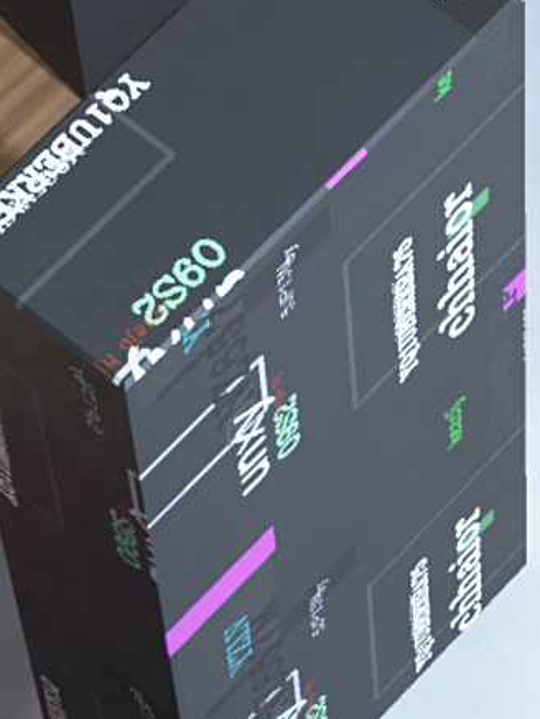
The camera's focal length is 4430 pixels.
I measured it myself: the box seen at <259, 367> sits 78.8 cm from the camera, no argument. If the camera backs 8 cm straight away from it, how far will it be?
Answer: 86.8 cm
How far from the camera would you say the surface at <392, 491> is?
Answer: approximately 88.2 cm
